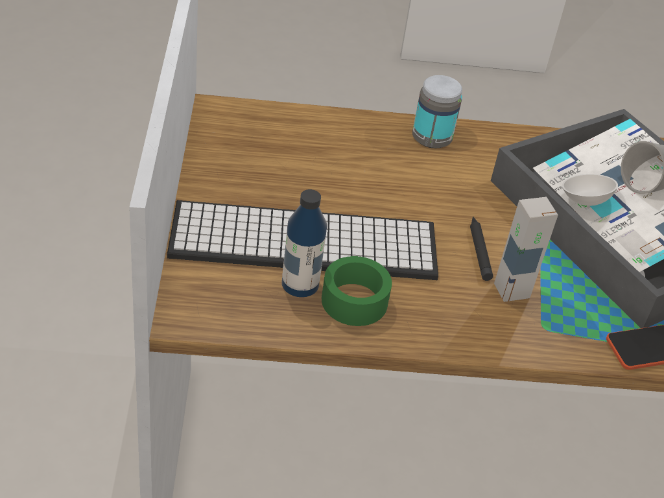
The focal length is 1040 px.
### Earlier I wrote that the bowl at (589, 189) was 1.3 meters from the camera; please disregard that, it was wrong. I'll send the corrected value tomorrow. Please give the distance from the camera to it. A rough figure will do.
1.8 meters

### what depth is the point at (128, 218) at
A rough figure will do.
2.9 meters

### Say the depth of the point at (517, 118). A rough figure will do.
3.5 meters

